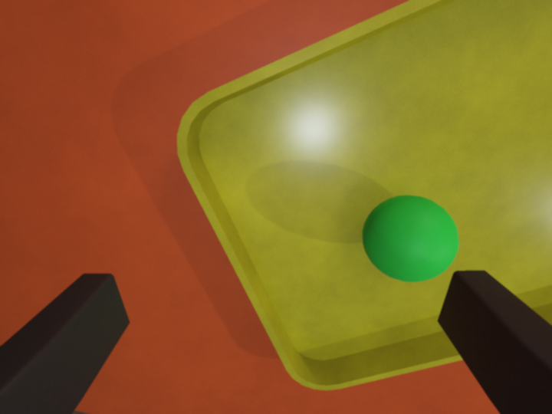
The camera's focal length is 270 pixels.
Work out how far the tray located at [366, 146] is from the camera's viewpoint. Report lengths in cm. approximately 18.5 cm
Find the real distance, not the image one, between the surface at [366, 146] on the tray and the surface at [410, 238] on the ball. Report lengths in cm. approximately 7.1 cm
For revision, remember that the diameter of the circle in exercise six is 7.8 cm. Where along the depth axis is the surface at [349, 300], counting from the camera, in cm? approximately 23 cm
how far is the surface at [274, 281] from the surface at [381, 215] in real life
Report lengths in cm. approximately 10.7 cm
